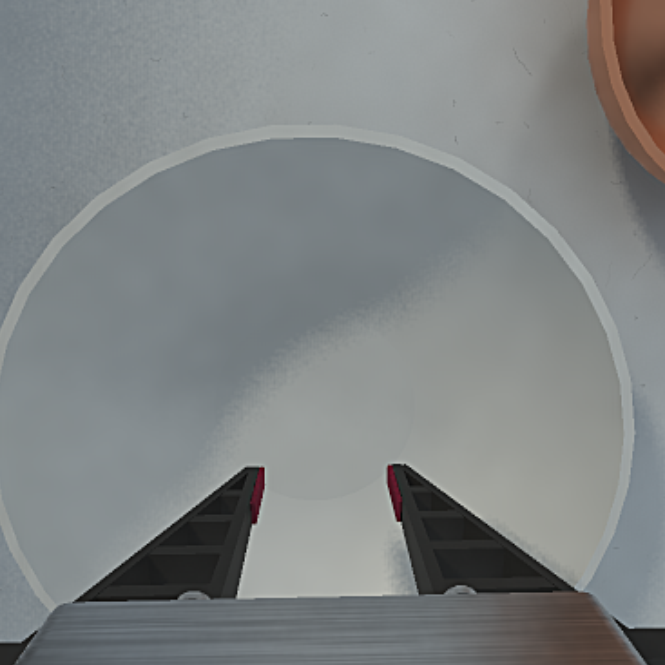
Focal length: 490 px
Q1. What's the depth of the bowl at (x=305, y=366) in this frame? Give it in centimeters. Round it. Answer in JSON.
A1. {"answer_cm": 18}

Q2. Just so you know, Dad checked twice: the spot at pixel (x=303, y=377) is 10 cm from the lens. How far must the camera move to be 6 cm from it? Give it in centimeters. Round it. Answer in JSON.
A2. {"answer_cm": 4}

